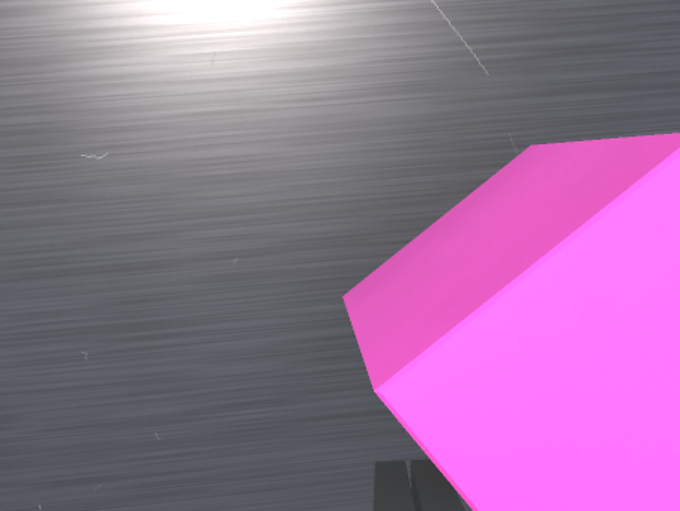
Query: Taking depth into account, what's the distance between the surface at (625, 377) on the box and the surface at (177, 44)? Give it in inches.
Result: 5.7 in.
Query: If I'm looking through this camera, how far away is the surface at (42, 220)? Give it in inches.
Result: 8.7 in.
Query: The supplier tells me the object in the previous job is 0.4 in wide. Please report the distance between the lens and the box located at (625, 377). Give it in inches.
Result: 5.2 in.
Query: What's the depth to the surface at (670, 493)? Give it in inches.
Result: 5.3 in.
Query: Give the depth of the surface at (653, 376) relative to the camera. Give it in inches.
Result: 5.2 in.
